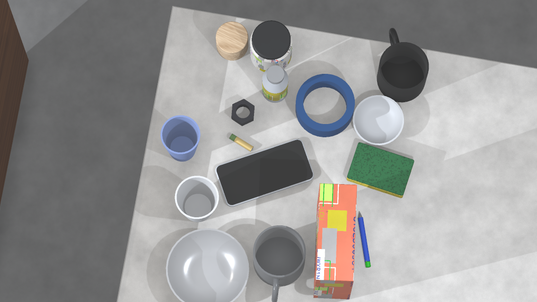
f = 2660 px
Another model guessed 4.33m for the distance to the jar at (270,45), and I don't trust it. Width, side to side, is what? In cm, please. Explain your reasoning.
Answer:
Distance ≈ 453.3 cm
Edges: (250, 46), (292, 46)
Size in pixels = 292 − 250 = 42 px
Actual size = distance × size in pixels ÷ focal length = 453.3 × 42 ÷ 2660 = 7.2 cm
